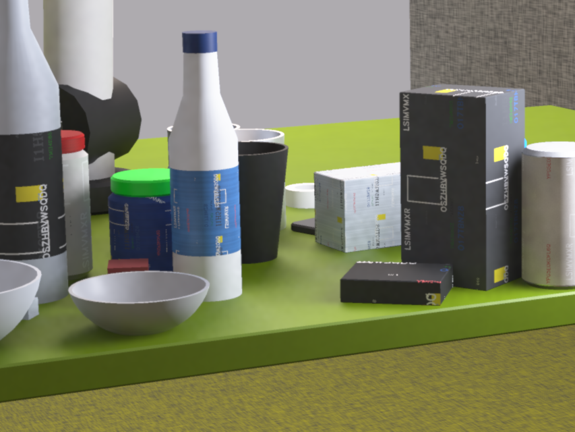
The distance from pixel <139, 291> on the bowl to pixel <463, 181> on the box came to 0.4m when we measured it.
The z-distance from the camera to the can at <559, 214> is 2.11m.
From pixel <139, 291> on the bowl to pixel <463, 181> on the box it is 0.4m.
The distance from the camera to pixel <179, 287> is 2.05m.
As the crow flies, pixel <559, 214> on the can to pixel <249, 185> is 0.4m.
